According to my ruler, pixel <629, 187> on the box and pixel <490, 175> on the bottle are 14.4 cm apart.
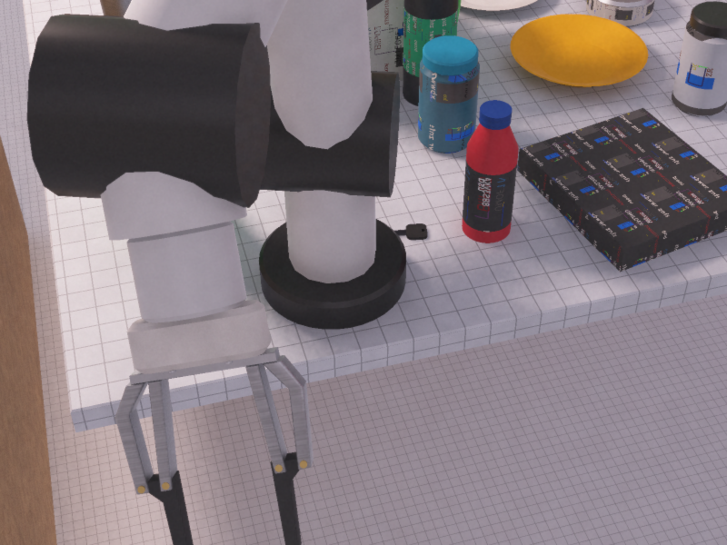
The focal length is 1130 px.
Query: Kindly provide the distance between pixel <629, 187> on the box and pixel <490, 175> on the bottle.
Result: 14.4 cm
